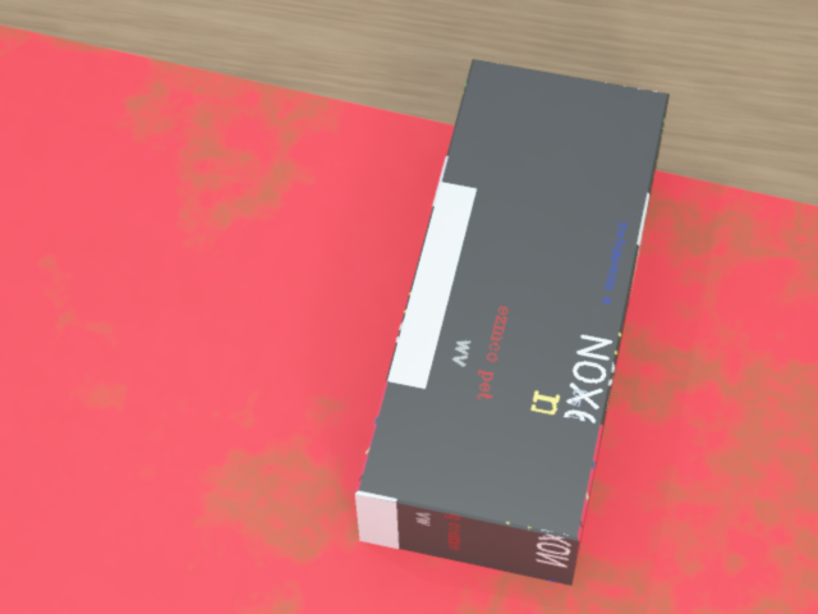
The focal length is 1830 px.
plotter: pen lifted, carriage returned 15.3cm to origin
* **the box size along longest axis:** 16.7cm
